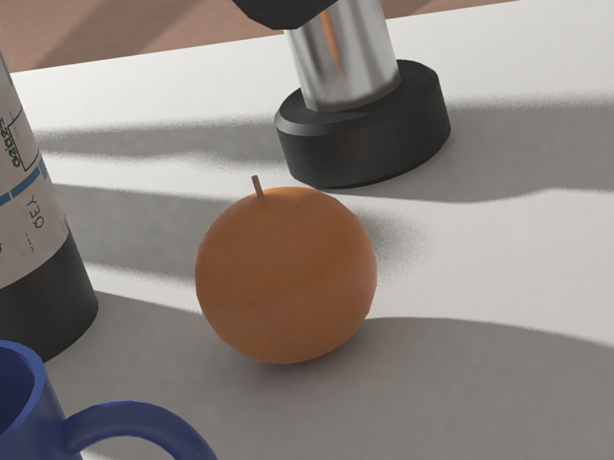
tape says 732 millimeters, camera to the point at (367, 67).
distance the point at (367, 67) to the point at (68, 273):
186 millimeters
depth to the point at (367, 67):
732 millimeters
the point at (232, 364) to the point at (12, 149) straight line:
139 millimeters
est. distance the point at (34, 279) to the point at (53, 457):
253 millimeters
